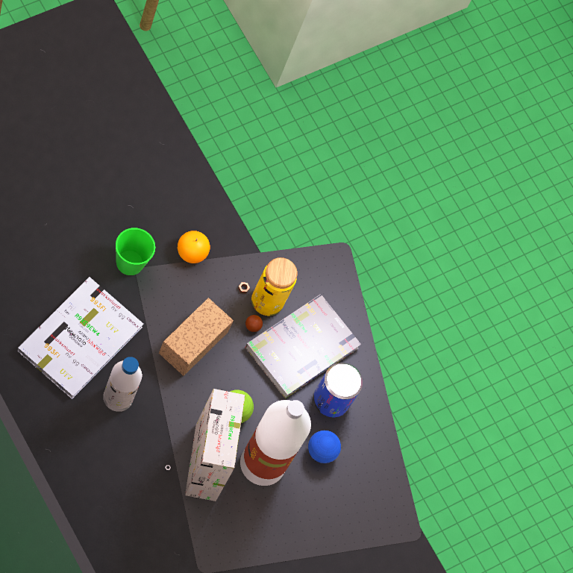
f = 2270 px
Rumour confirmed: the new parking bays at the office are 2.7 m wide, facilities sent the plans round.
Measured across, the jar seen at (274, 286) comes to 0.06 m.
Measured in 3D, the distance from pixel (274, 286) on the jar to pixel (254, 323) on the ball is 0.11 m.
